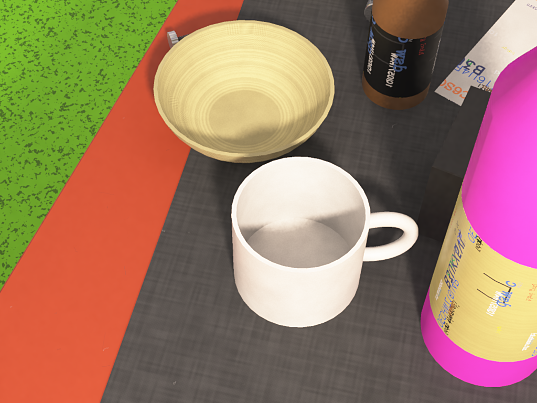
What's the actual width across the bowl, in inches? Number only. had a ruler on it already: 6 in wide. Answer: 6
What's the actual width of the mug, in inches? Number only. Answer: 4.9
